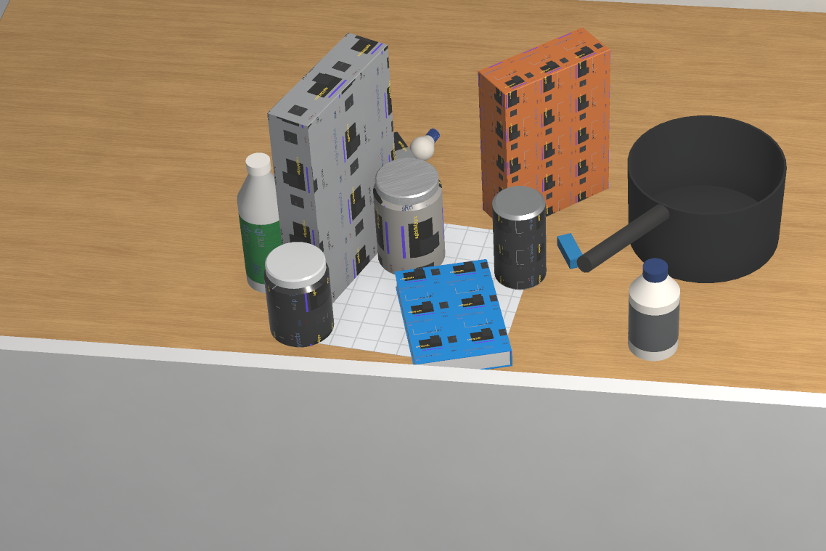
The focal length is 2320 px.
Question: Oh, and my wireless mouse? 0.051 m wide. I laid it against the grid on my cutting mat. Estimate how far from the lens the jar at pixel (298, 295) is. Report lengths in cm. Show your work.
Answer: Physical size ~ 7.7 cm
Opposite edges: (267, 298), (330, 290)
Size in pixels = sqrt((330 - 267)**2 + (298 - 290)**2) = 64 px
Depth = focal length * physical size / size in pixels = 2320 * 7.7 / 64 = 279.1 cm
